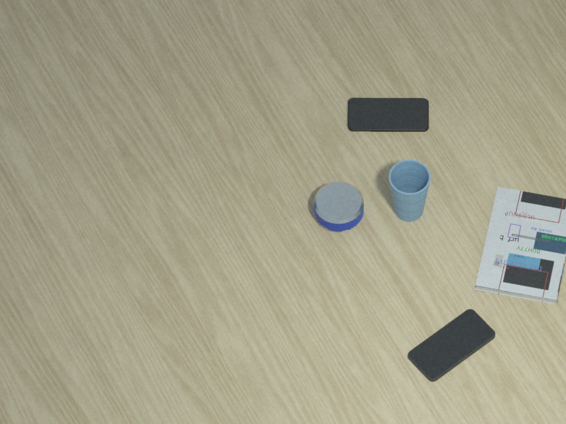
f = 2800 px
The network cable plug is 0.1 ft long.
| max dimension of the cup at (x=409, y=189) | 0.4 ft |
